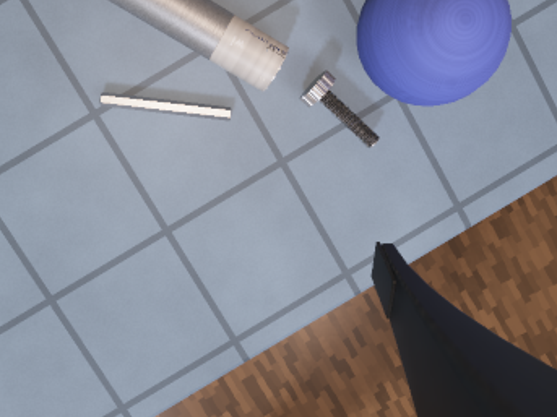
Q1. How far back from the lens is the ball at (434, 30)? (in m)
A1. The z-distance from the camera to the ball at (434, 30) is 0.185 meters.

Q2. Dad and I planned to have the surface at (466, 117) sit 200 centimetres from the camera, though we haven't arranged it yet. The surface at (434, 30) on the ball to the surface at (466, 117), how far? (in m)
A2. The 3D distance between the surface at (434, 30) on the ball and the surface at (466, 117) comes to 0.065 meters.

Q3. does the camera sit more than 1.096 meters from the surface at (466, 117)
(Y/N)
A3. N

